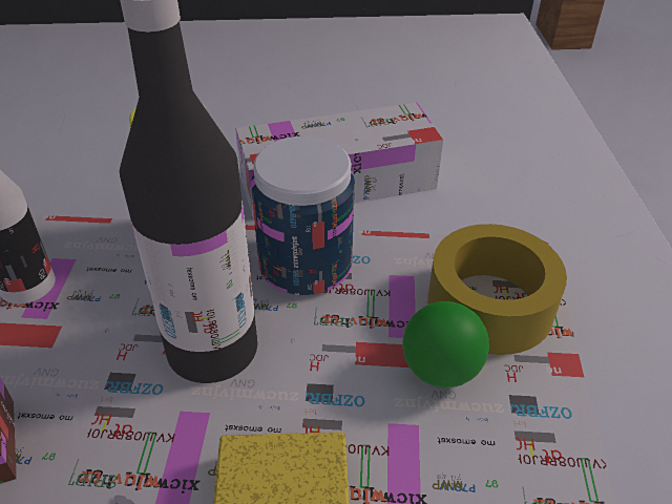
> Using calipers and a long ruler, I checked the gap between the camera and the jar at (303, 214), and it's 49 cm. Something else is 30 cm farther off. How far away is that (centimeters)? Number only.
79
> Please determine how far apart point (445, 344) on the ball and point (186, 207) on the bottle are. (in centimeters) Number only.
19.1
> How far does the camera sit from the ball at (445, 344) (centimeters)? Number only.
45
